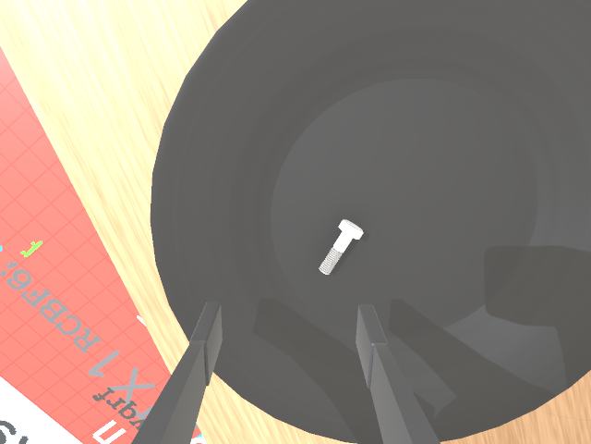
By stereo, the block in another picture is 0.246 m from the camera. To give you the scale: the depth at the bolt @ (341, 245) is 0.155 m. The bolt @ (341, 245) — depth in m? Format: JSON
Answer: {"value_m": 0.155}
